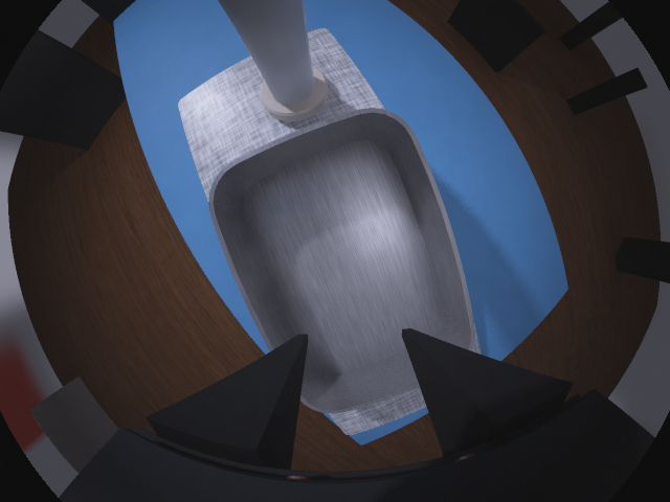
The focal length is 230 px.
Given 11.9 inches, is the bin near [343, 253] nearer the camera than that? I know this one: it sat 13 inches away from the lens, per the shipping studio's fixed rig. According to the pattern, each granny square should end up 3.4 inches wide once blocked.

nope

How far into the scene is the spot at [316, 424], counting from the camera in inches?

It's 47.9 inches away.

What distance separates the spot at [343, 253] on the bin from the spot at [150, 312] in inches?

I get 60.1 inches.

